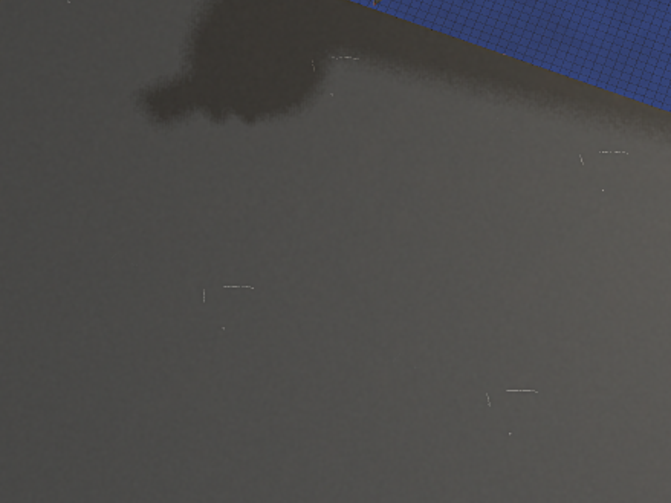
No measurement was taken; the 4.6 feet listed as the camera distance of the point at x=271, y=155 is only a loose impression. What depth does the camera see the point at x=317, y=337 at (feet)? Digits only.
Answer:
5.5
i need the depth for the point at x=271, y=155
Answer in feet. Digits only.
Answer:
5.7
